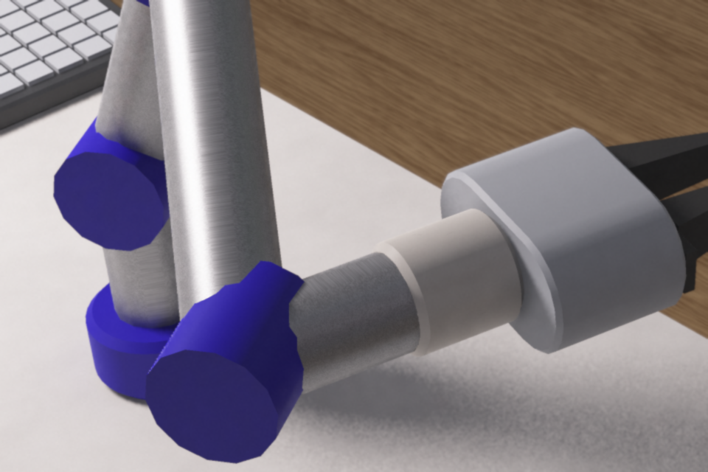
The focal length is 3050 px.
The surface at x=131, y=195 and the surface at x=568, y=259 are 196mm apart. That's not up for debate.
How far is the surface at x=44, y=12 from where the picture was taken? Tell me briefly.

The camera is separated from the surface at x=44, y=12 by 1285mm.

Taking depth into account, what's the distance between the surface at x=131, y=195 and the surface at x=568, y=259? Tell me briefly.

The surface at x=131, y=195 and the surface at x=568, y=259 are 196mm apart.

